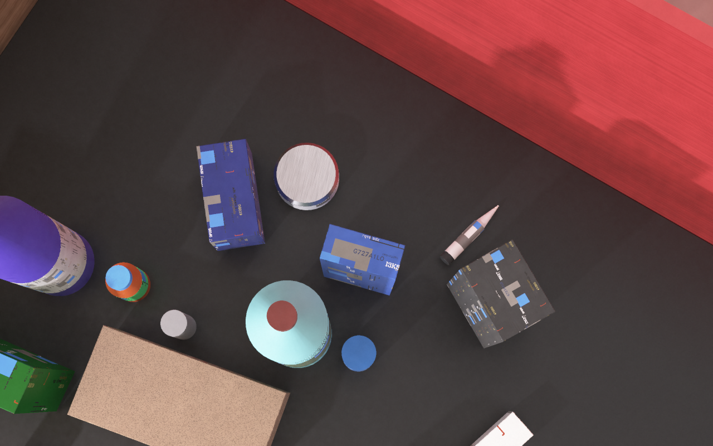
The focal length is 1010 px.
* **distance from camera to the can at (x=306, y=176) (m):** 1.306
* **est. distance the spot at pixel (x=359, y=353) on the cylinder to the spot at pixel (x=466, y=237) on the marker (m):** 0.212
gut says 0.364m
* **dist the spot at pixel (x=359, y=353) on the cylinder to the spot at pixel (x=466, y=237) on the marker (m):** 0.212
